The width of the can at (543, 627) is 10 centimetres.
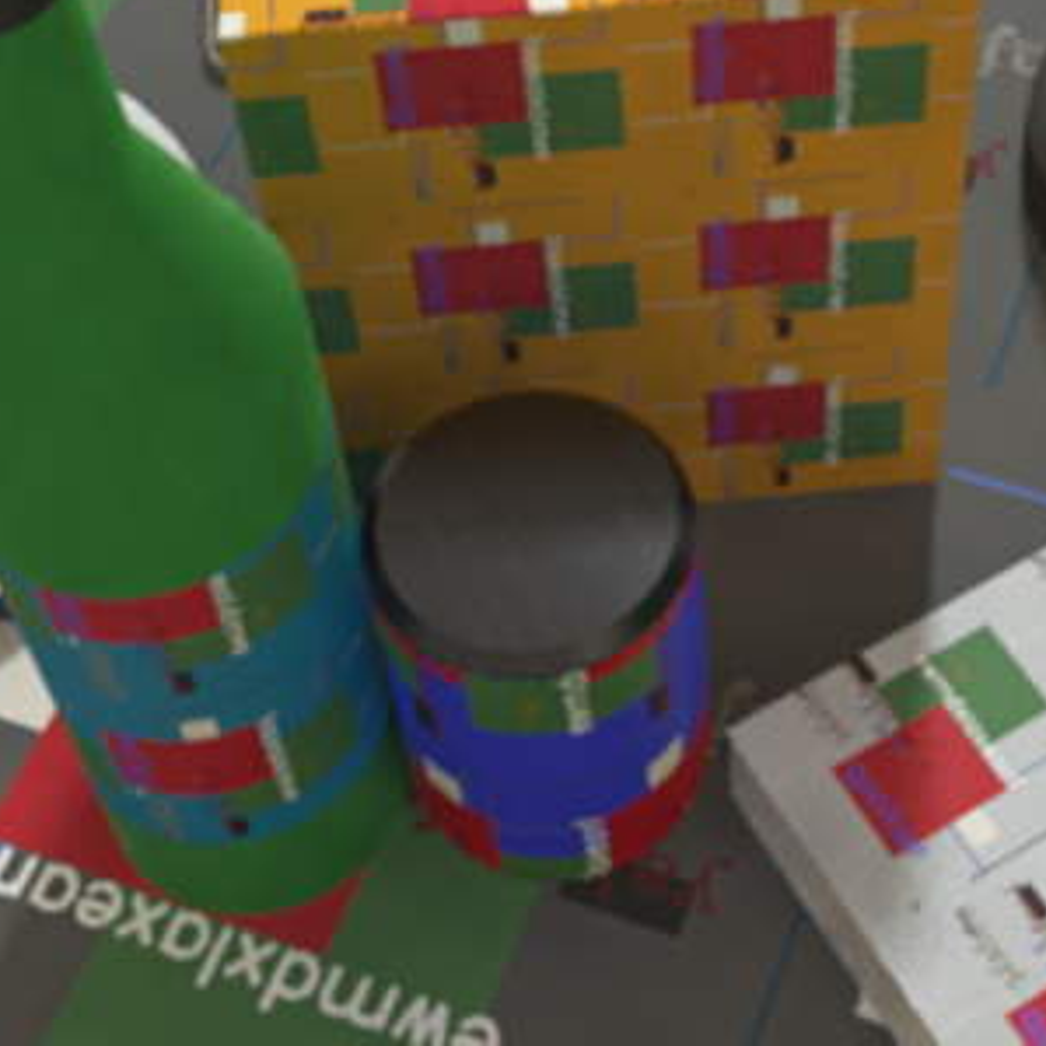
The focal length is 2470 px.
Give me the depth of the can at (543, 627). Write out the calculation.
Real size ≈ 10.0 cm, as given
Edges: (383, 643), (701, 627)
Size in the image = sqrt((701 - 383)^2 + (643 - 627)^2) = 318 px
Depth = focal length * real size / size in the image = 2470 * 10.0 / 318 = 77.7 cm
